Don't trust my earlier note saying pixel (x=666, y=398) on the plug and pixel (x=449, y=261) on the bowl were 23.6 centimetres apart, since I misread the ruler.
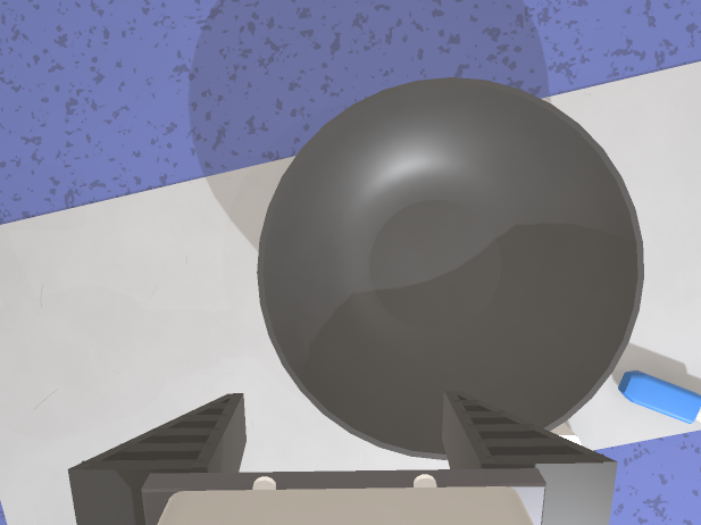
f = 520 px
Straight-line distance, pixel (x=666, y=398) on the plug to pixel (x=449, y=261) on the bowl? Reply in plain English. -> The distance is about 14.4 centimetres.
